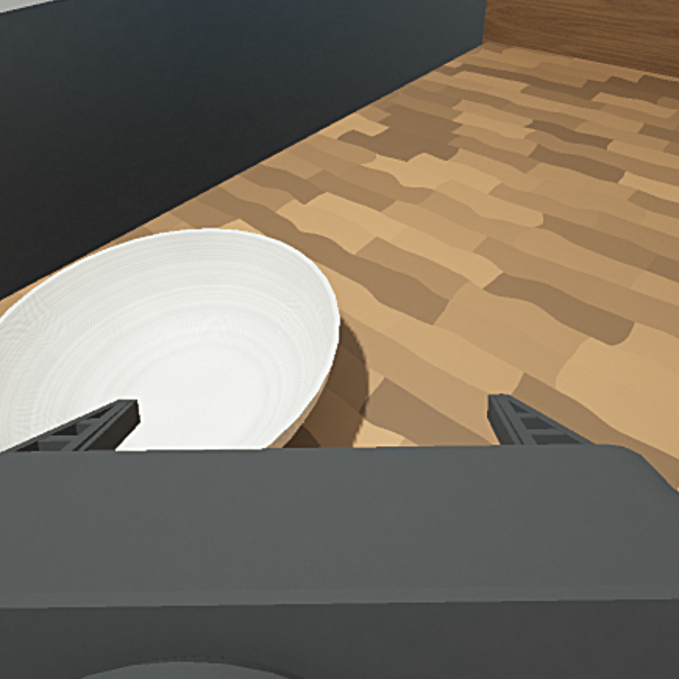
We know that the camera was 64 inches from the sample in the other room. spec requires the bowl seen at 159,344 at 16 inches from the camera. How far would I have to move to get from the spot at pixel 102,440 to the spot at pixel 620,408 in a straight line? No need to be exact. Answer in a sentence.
The 3D distance between the spot at pixel 102,440 and the spot at pixel 620,408 comes to 11 inches.
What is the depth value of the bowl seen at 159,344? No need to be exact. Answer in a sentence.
Measured from the camera, the bowl seen at 159,344 is 14 inches away.
